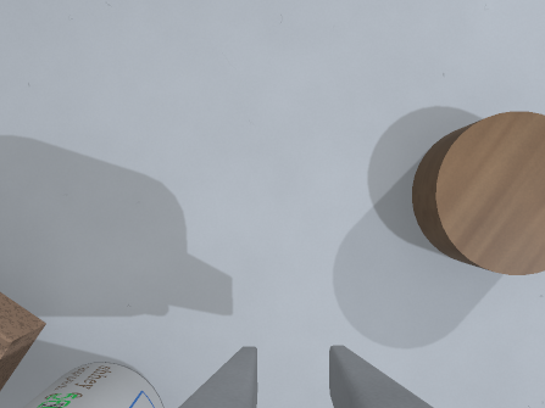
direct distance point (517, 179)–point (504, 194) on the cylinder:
0.007 m
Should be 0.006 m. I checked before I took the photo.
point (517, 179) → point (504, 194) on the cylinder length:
0.006 m
